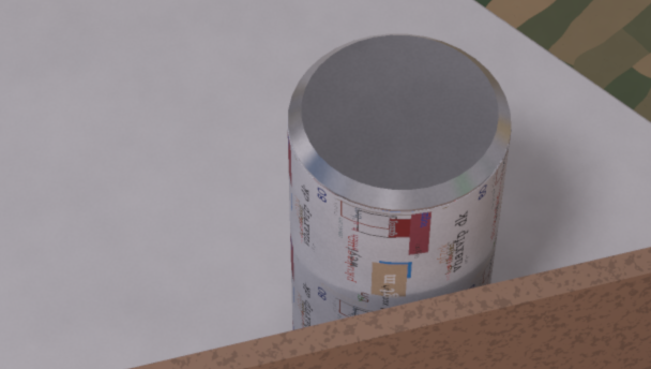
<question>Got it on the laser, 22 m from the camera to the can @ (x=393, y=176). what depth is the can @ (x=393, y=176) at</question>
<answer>Roughly 0.524 m. The 22 m figure must have the wrong number or unit.</answer>
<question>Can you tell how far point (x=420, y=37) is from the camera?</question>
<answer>0.555 m</answer>
